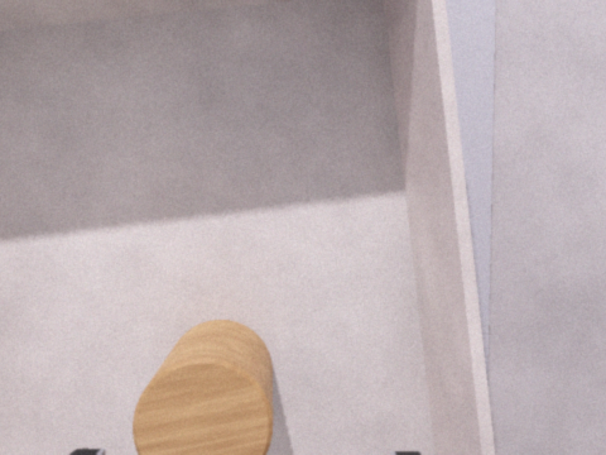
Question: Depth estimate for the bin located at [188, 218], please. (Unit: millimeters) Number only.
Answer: 221

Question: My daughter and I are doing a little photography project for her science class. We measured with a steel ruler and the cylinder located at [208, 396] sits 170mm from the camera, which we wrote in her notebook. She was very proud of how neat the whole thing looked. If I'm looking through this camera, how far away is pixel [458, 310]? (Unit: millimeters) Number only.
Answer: 178

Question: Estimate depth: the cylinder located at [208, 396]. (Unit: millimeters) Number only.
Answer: 170

